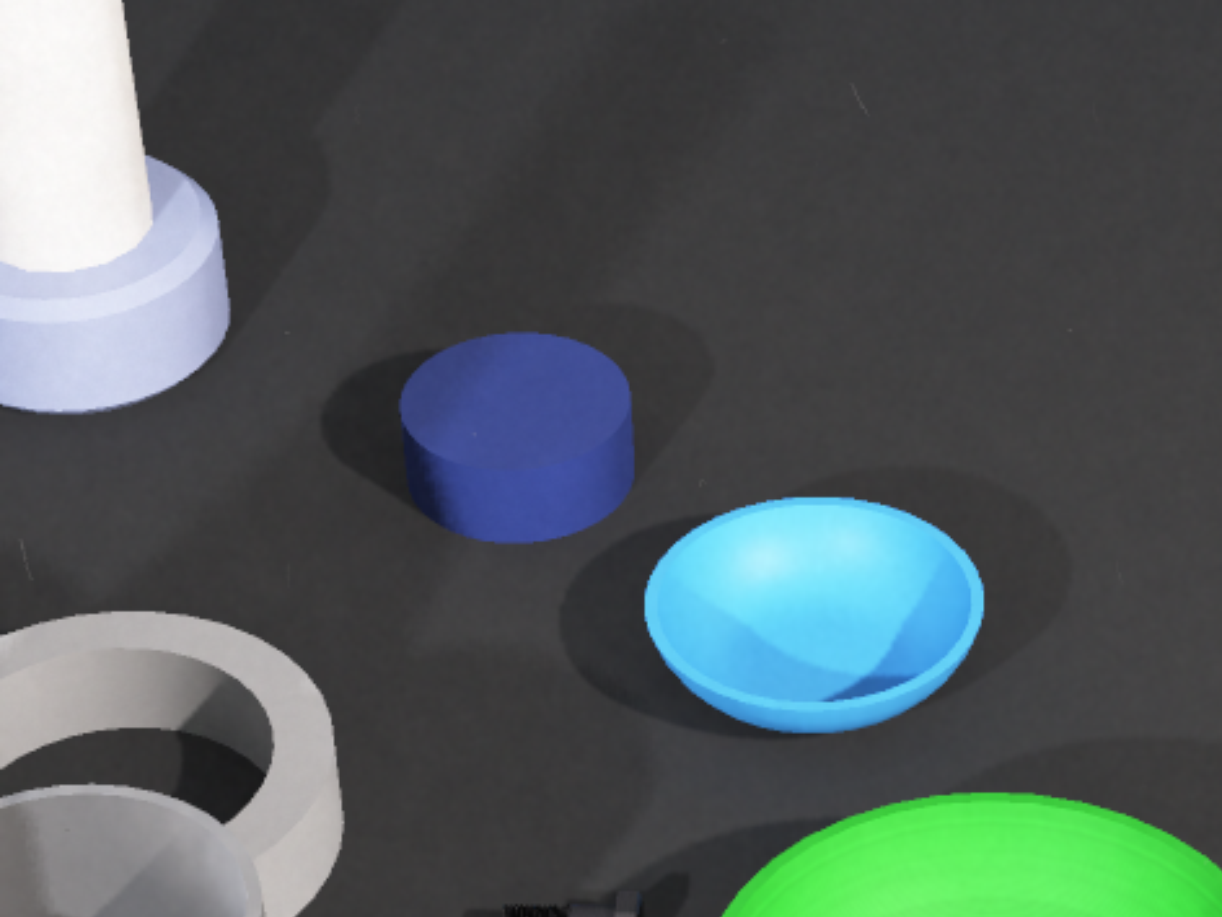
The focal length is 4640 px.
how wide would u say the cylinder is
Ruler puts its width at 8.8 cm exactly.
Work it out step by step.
Real size = 8.8 cm (as stated)
There's nothing to calculate: the width is 8.8 cm.
